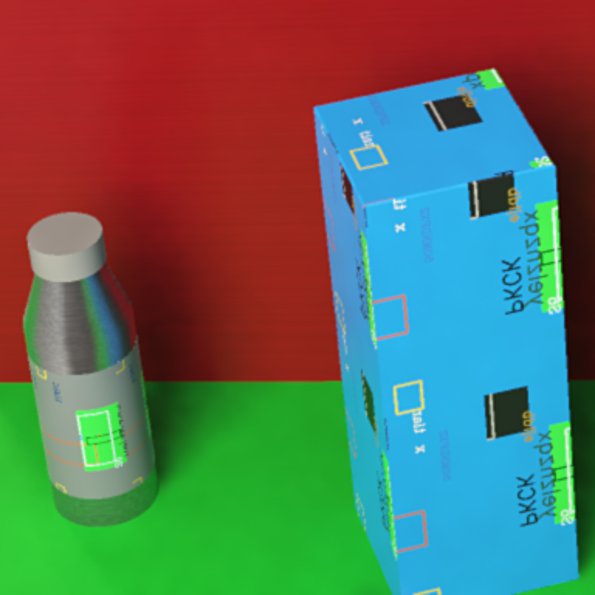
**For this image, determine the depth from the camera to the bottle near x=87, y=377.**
124.6 cm

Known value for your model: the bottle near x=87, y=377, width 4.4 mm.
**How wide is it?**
It looks closer to 4.4 cm, so I'd double-check that 4.4 mm.

